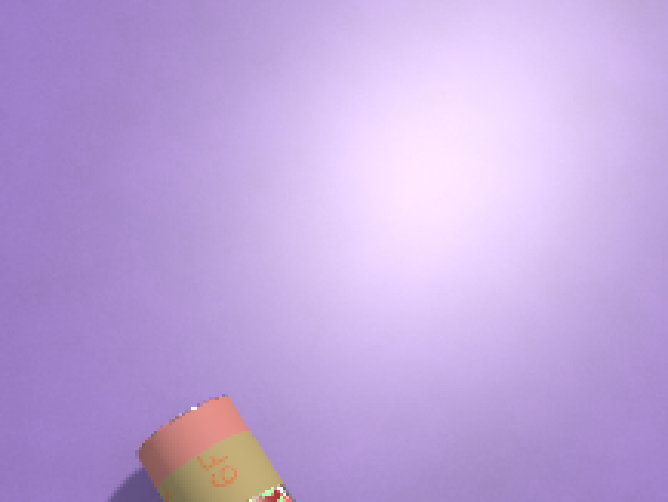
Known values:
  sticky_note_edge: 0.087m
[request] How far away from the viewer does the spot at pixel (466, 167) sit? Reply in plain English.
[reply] Somewhere near 0.269m.
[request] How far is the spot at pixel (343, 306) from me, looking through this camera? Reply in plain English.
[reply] Looks like 0.246m.
